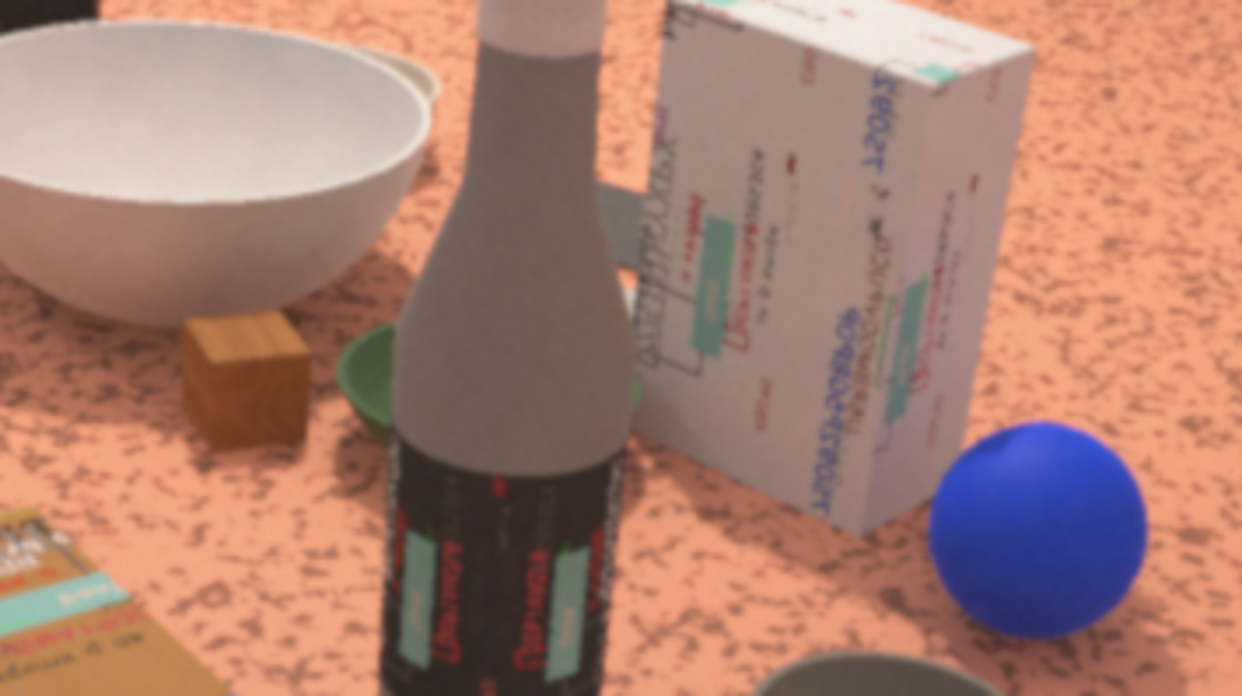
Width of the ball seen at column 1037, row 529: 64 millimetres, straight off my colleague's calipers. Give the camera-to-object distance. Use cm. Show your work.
Real size: about 6.4 cm (as stated)
Edge pixels: (928, 531), (1145, 531)
Size in pixels = 1145 - 928 = 217 px
Focal length: about 2500 px
Distance from the camera = focal length * real size / size in pixels = 2500 * 6.4 / 217 = 73.7 cm
